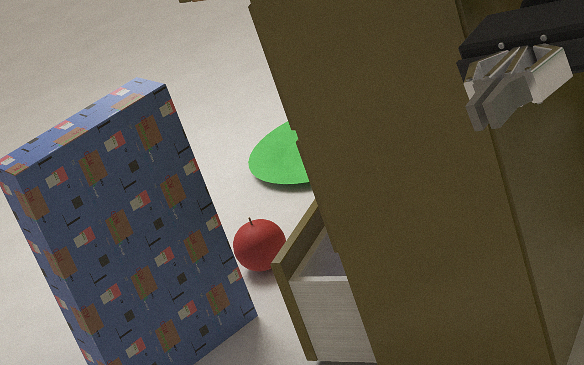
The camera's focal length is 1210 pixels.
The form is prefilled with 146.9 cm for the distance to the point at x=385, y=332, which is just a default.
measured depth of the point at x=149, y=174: 125.2 cm
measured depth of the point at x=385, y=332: 117.7 cm
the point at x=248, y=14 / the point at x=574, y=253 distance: 121 cm
